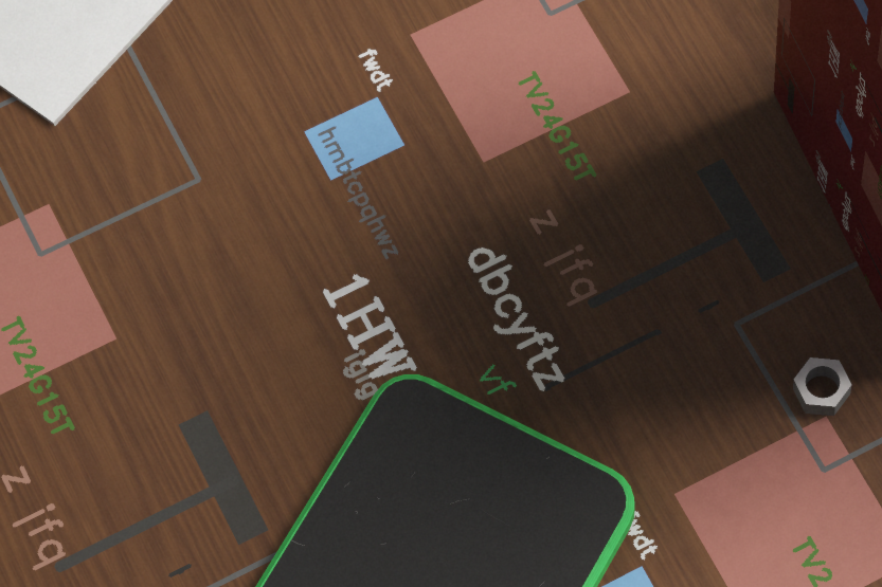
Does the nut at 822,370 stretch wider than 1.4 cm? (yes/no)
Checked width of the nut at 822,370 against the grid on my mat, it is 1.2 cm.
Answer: No
